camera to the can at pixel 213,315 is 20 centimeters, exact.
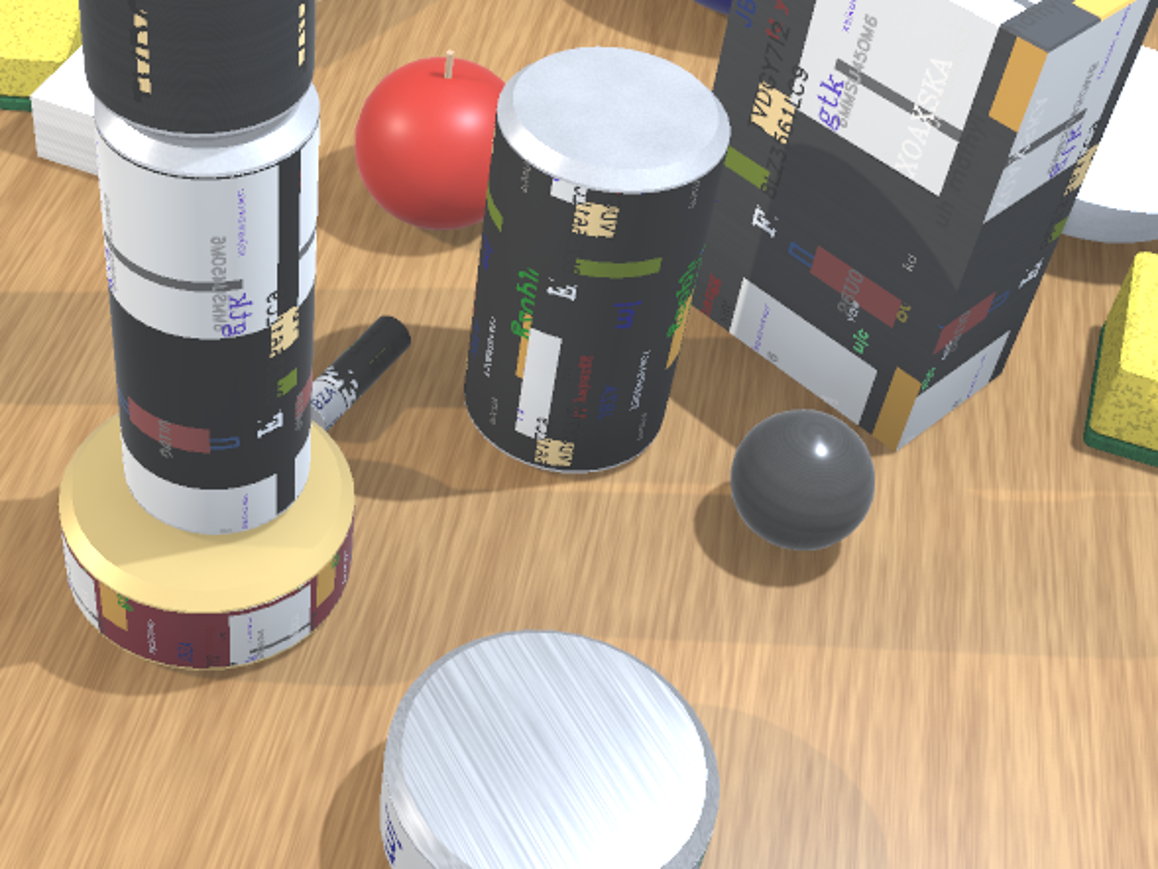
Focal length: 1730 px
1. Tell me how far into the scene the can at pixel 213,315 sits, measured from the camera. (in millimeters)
The camera is 200 millimetres from the can at pixel 213,315.
